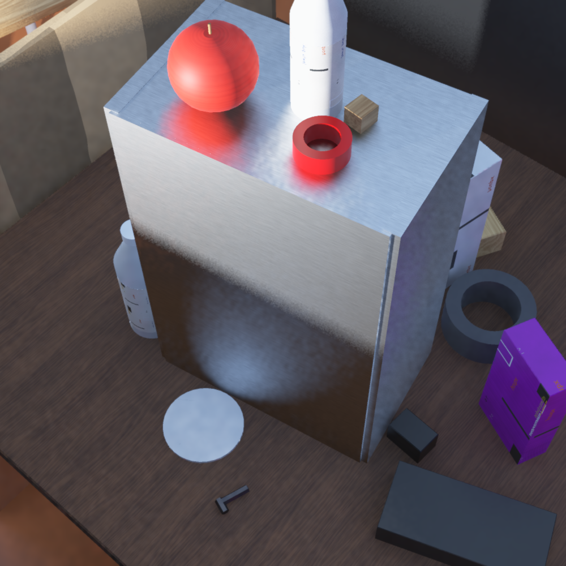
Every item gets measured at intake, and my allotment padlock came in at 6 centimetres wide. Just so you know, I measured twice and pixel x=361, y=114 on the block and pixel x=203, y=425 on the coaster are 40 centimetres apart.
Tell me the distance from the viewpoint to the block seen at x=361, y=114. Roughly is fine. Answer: 65 centimetres.
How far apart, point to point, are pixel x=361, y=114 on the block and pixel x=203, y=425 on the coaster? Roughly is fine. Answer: Based on your figure, 40 centimetres.
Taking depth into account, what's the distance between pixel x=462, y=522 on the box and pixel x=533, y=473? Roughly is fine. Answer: It comes to 10 centimetres.
